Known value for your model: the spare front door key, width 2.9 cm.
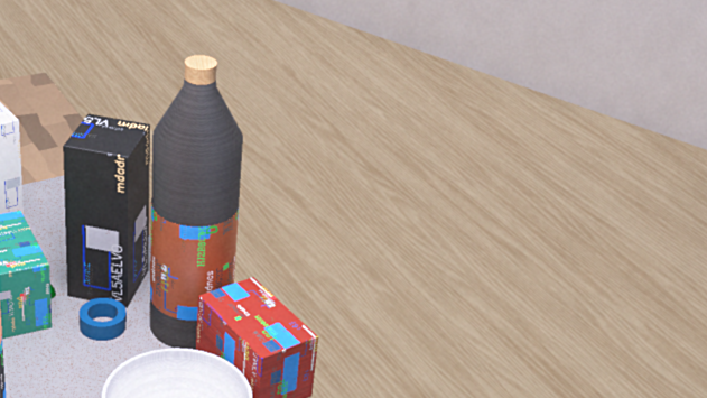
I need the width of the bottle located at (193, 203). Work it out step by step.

Depth ≈ 119.2 cm
Endpoints: (151, 201), (237, 203)
Apparent size = √((237 − 151)² + (203 − 201)²) = 86 px
Focal length ≈ 1210 px
True size = depth × apparent size / focal length = 119.2 × 86 / 1210 = 8.5 cm
